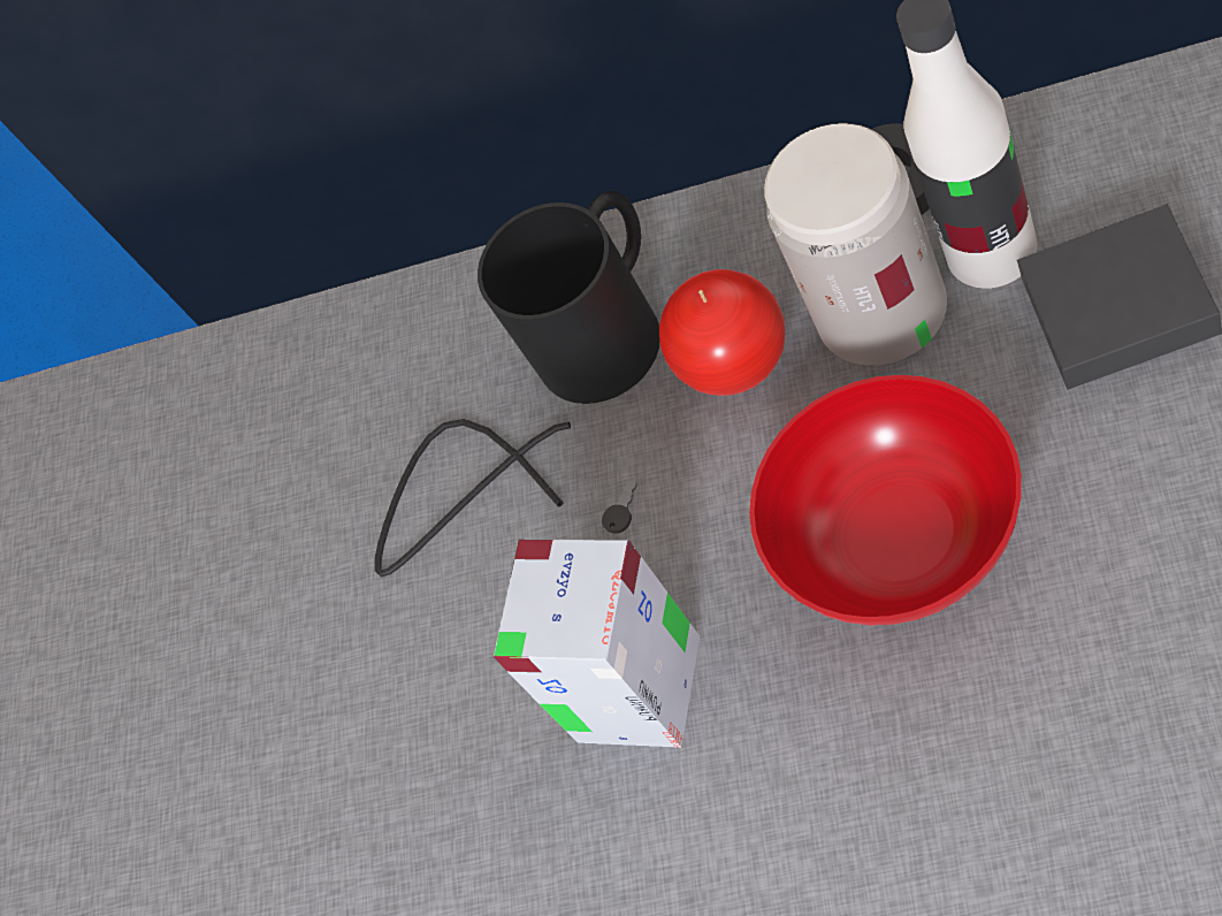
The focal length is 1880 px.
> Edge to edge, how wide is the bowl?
Approximately 16cm.
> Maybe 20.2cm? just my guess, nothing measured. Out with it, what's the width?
Approximately 16cm.
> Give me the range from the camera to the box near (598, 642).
Approximately 101.3cm.
